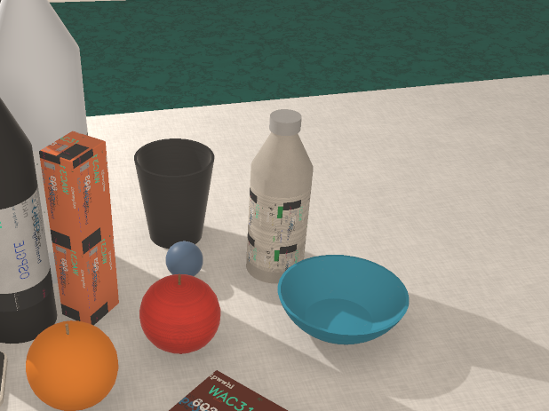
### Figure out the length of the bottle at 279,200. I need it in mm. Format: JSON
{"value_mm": 180}

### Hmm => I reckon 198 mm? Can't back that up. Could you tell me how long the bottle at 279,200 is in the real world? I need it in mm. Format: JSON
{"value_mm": 180}

